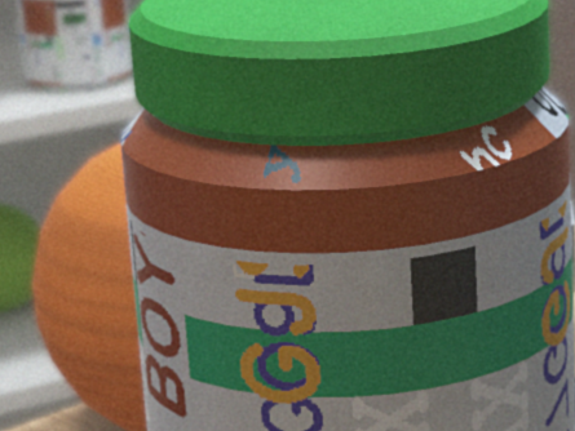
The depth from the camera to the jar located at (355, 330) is 30.2 cm.
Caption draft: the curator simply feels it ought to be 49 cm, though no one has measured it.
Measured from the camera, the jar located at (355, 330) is 30.2 cm away.
